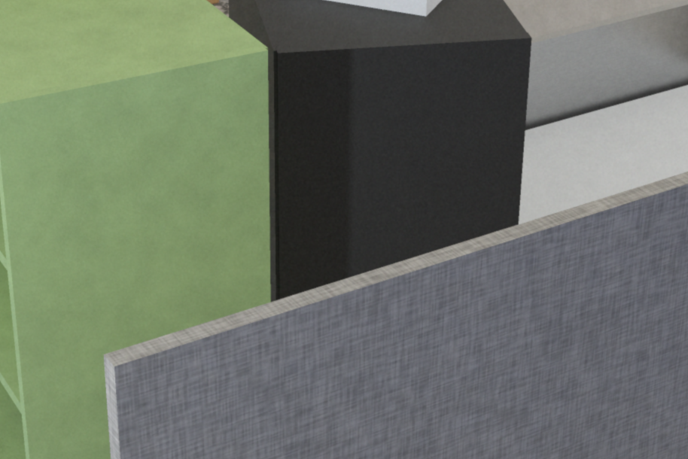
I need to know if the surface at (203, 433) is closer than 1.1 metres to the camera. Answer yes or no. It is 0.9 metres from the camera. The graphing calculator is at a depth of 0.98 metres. Yes
